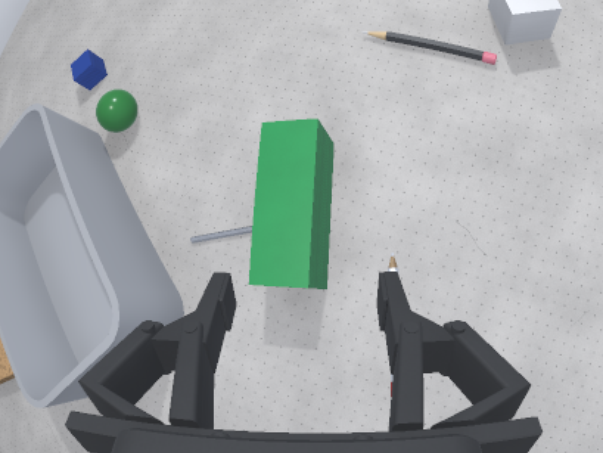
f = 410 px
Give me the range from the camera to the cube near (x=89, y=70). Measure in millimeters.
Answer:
367 millimetres.
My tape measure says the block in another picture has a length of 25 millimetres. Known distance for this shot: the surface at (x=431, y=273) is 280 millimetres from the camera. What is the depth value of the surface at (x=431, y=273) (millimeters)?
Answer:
280 millimetres.
